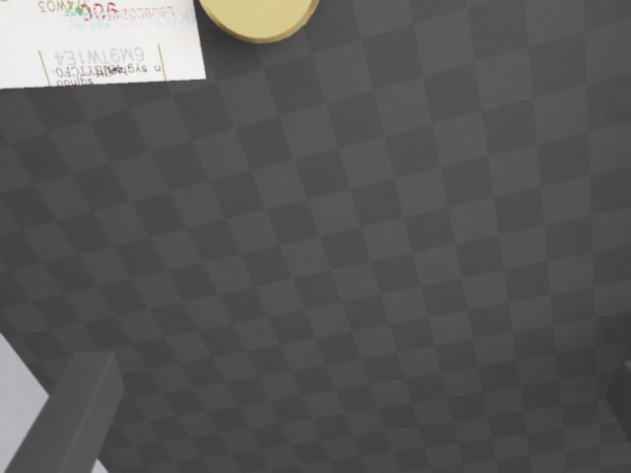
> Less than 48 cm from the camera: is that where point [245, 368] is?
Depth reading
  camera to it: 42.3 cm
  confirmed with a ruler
Yes.
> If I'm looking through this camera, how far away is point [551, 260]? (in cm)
35.4
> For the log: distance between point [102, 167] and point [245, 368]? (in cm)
19.3
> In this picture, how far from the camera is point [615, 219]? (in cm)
33.5
